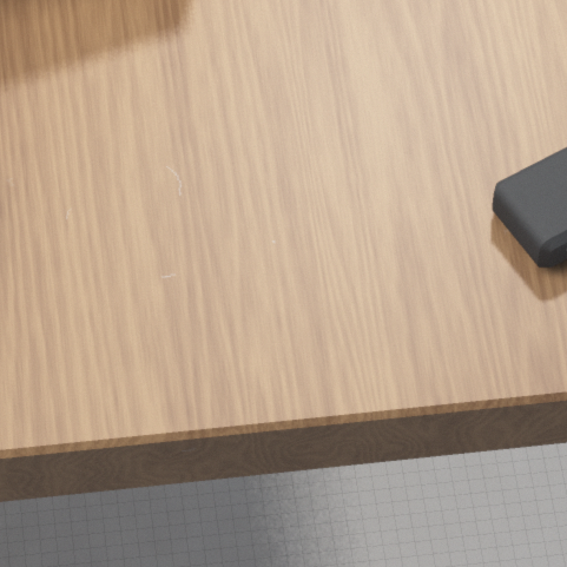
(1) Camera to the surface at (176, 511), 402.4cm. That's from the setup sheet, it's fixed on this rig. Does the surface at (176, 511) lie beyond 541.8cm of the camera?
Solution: No
